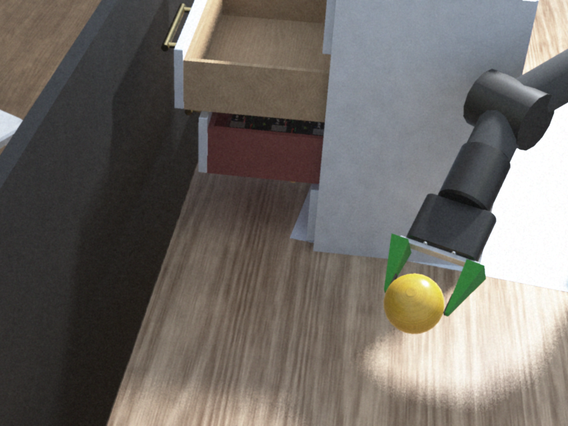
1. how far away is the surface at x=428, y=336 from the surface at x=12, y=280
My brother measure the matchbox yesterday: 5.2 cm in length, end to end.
about 57.5 cm
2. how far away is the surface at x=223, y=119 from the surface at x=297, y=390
about 44.4 cm
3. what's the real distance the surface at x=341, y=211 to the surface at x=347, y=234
about 4 cm
